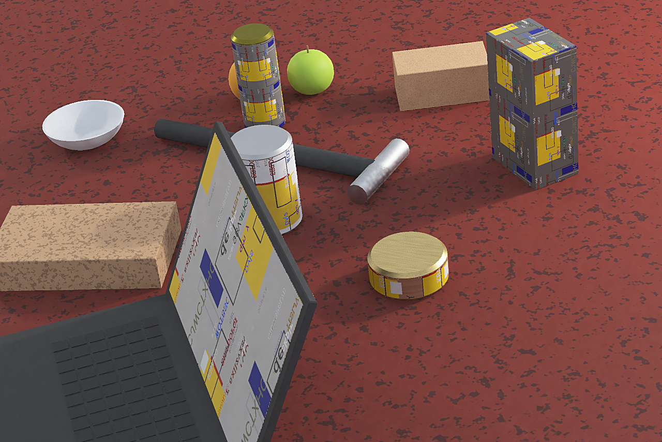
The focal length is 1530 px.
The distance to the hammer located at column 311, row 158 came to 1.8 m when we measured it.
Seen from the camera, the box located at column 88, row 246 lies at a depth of 1.7 m.
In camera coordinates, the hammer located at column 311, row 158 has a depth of 1.8 m.
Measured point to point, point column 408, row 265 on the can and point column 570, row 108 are 0.3 m apart.
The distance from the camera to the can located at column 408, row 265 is 1.6 m.
